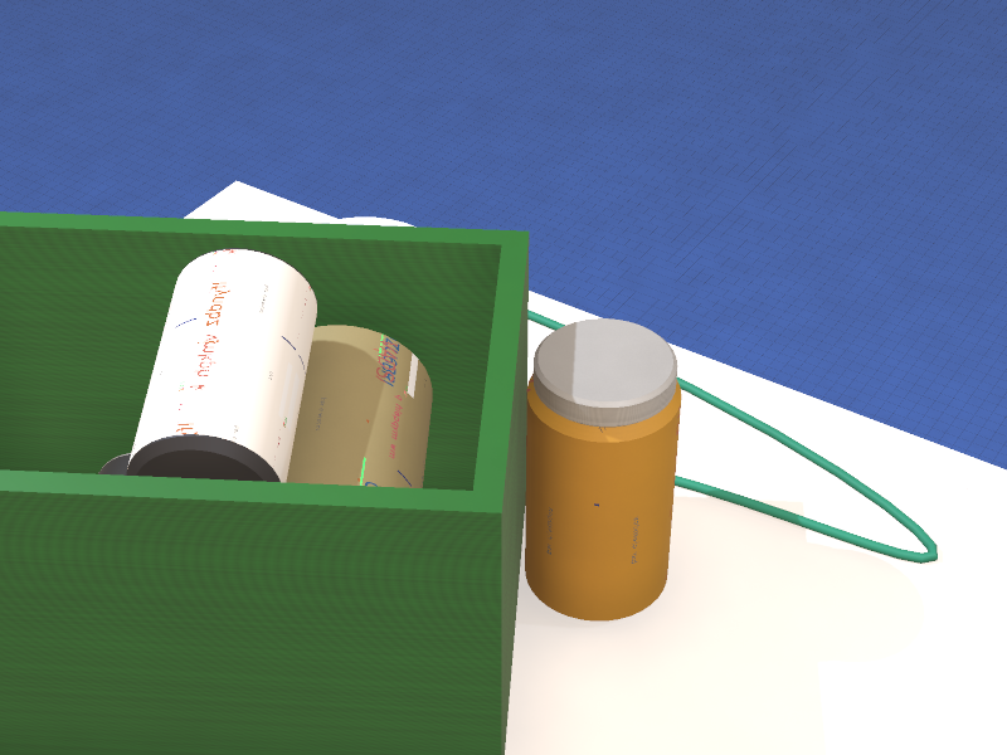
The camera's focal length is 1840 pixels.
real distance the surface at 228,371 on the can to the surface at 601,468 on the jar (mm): 181
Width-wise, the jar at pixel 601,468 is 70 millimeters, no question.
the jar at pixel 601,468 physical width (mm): 70
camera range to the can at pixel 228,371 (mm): 773
